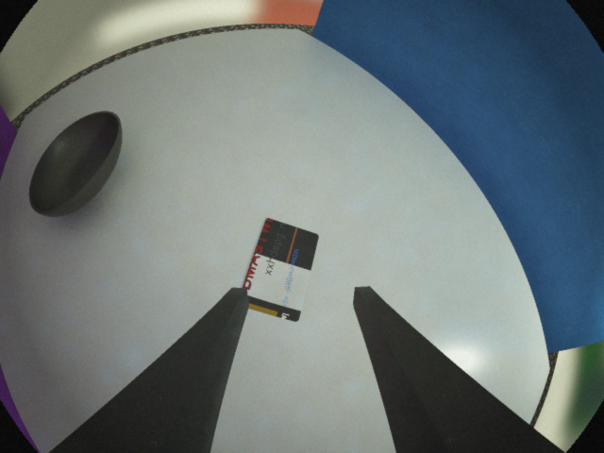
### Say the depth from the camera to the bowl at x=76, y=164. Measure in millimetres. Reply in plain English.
In camera coordinates, the bowl at x=76, y=164 has a depth of 166 mm.

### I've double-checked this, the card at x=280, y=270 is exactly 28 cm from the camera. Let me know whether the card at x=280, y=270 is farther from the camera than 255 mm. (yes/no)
Yes.

